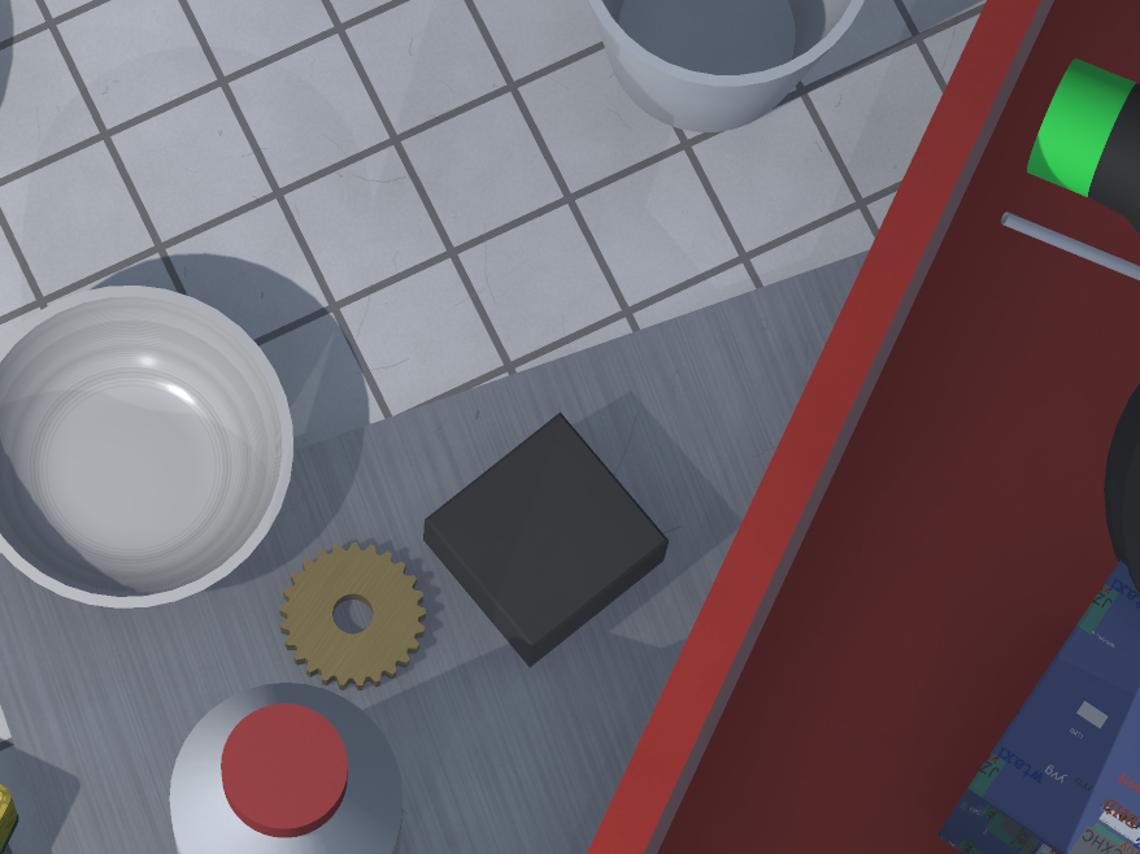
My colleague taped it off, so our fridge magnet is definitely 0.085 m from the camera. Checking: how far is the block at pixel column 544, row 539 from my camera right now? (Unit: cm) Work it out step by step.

Real size ≈ 4.9 cm
Opposite edges: (471, 598), (617, 481)
Size in the image = sqrt((617 - 471)^2 + (598 - 481)^2) = 187 px
Focal length ≈ 5330 px
Depth = focal length * real size / size in the image = 5330 * 4.9 / 187 = 139.7 cm
